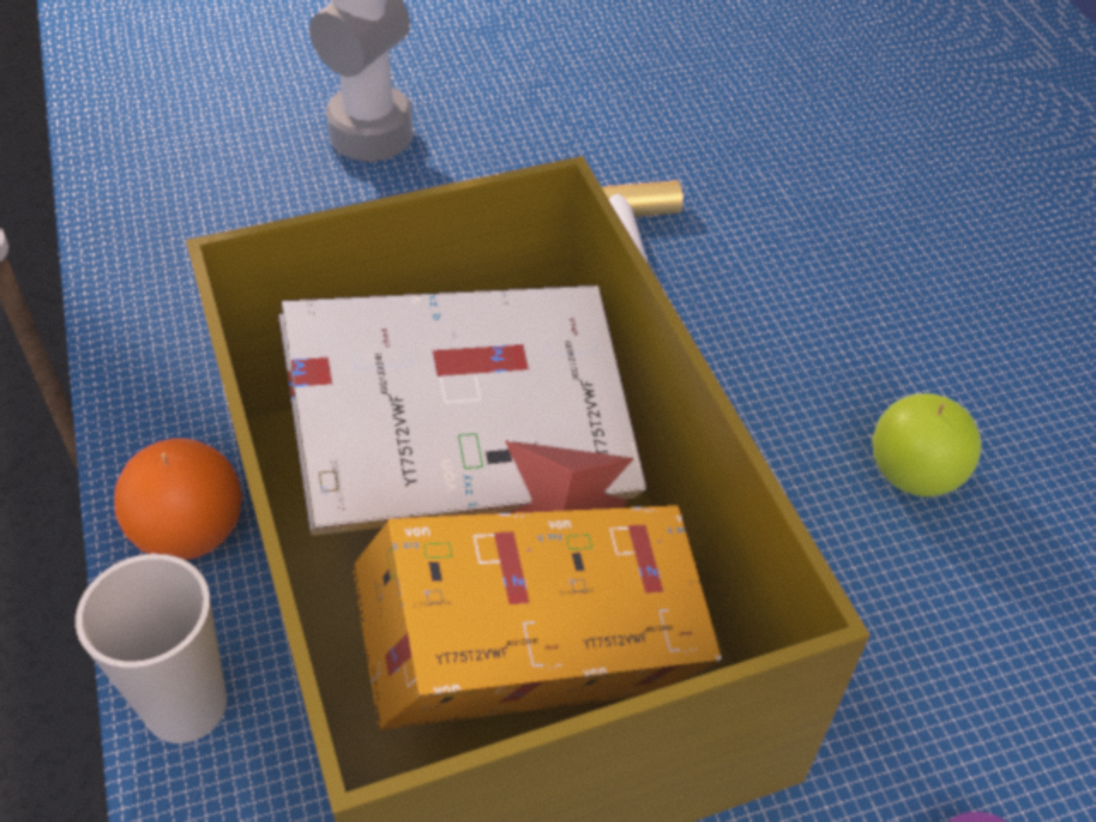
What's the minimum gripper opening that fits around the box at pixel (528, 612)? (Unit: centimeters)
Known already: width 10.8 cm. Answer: 10.8 cm
